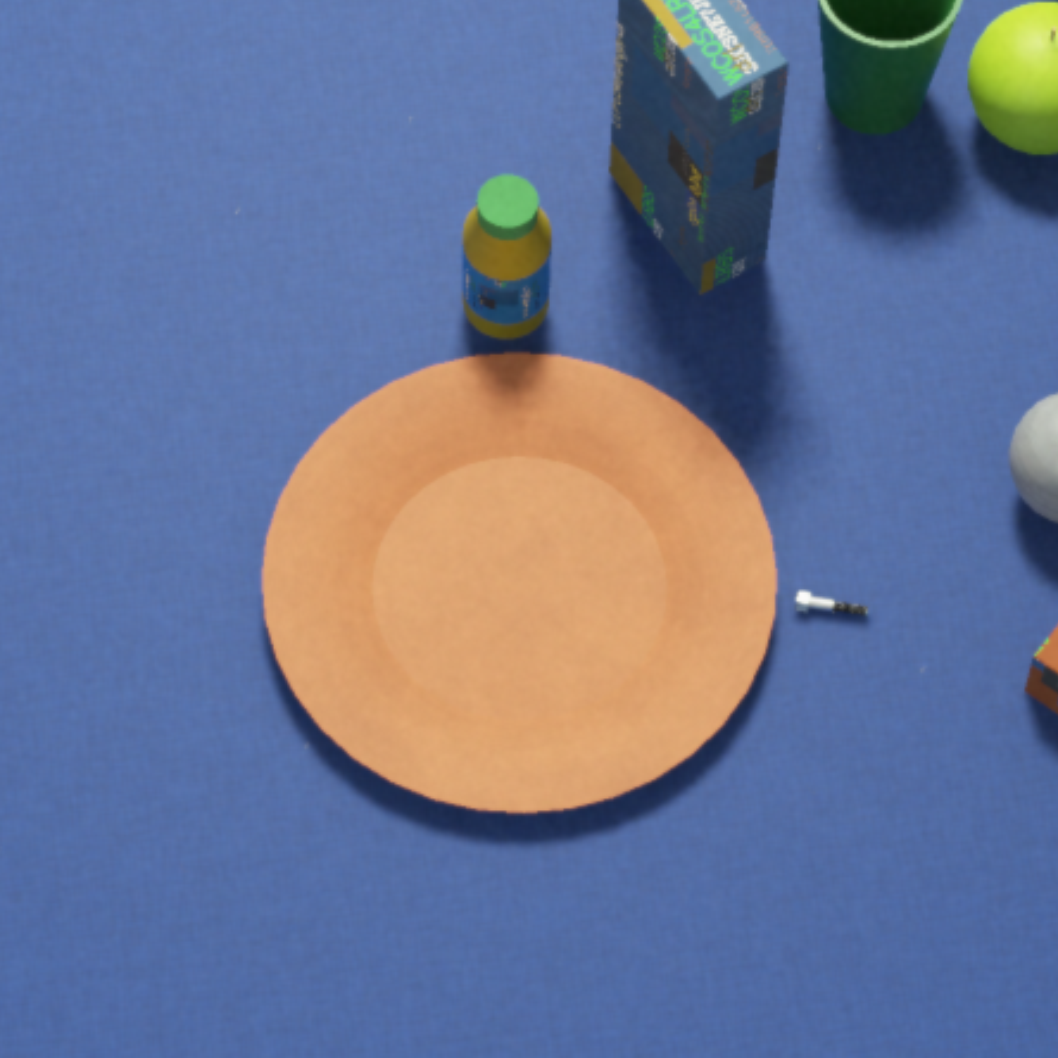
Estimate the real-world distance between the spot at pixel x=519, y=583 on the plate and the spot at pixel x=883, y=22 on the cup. 0.37 m
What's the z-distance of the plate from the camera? 2.26 m
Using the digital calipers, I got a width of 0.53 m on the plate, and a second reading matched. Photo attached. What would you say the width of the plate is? 0.53 m
